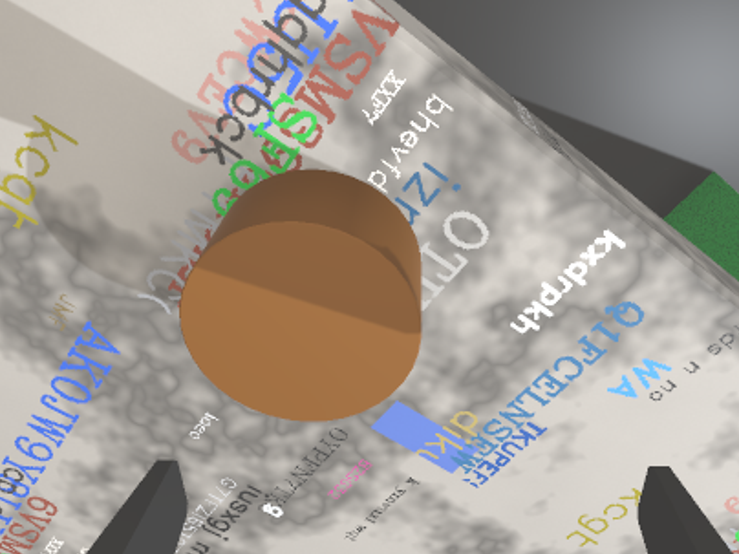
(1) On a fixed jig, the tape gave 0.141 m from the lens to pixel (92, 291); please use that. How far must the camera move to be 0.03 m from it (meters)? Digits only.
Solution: 0.111
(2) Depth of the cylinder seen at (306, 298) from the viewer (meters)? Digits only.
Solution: 0.11
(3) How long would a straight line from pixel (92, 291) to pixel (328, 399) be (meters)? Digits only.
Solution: 0.058
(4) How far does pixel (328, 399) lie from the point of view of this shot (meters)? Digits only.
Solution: 0.121
